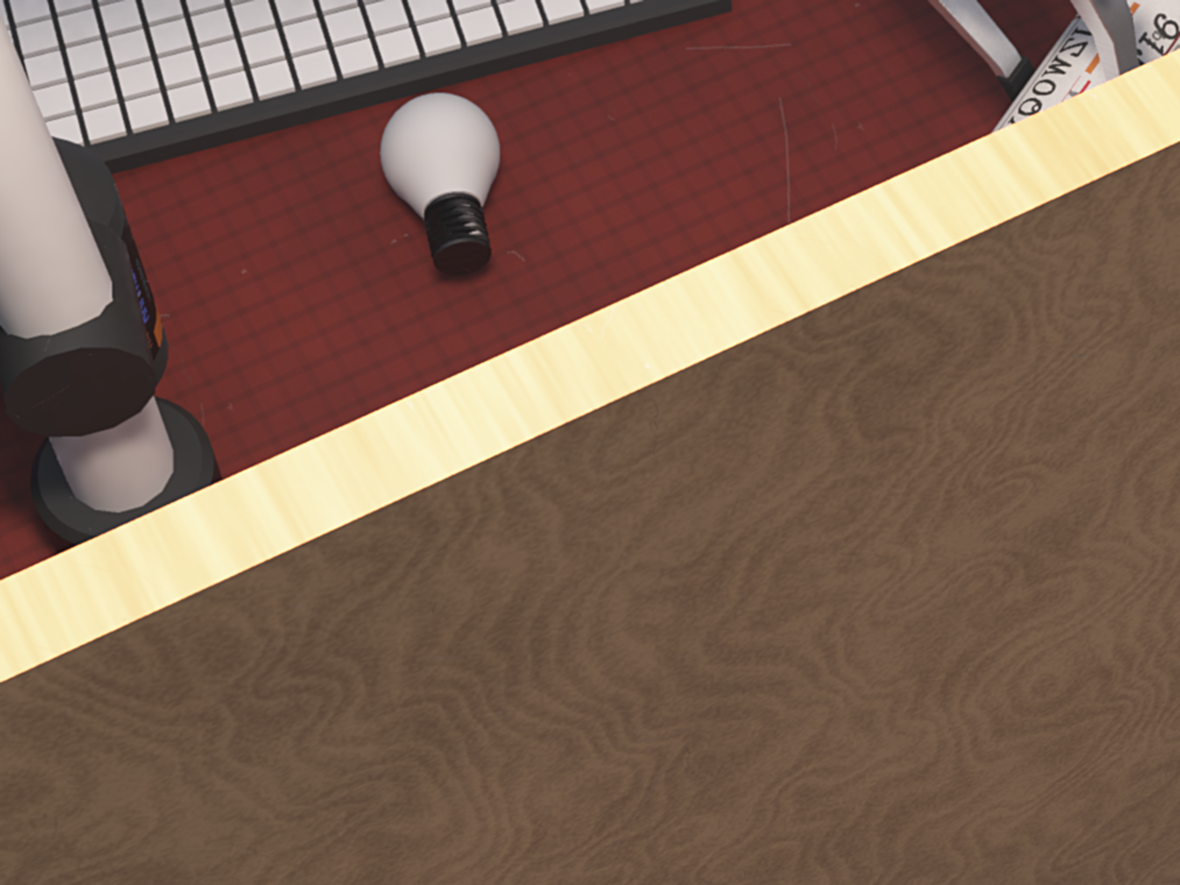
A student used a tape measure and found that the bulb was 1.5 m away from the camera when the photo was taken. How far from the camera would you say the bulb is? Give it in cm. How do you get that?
Depth = 150.0 cm (as stated)
There's nothing to calculate: the depth is 150.0 cm.
